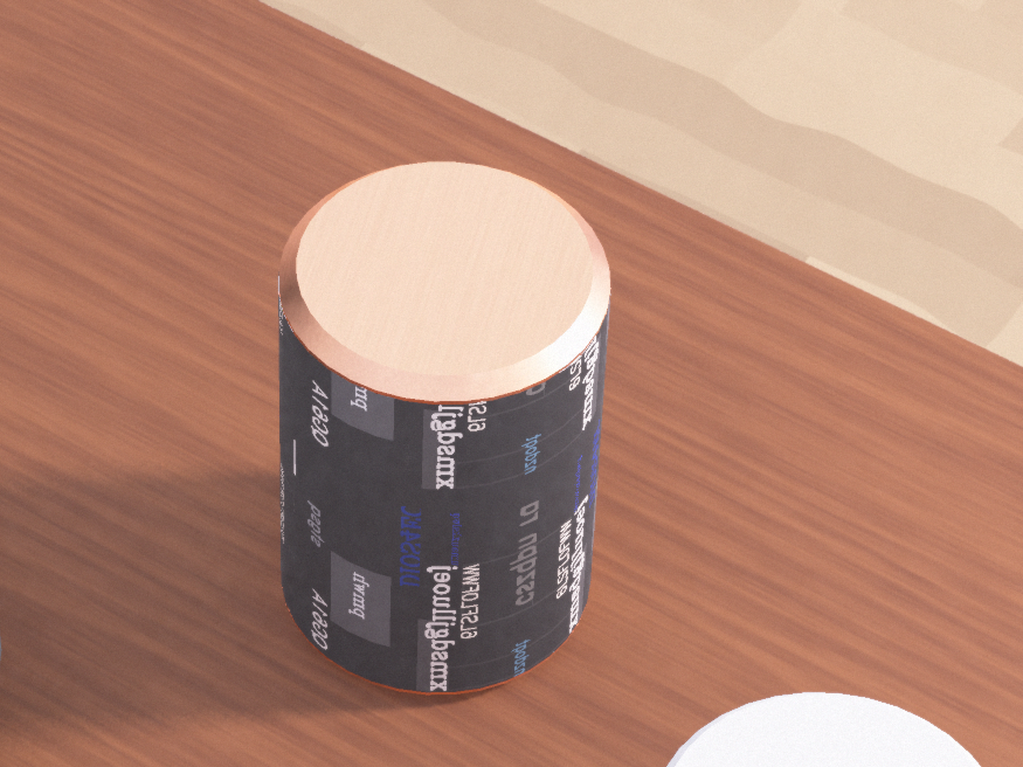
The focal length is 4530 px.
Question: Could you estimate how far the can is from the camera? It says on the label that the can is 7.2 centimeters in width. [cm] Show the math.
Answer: Real size ≈ 7.2 cm (from the question)
Endpoints: (280, 428), (600, 428)
Size in the image = 600 - 280 = 320 px
Depth = focal length * real size / size in the image = 4530 * 7.2 / 320 = 101.9 cm
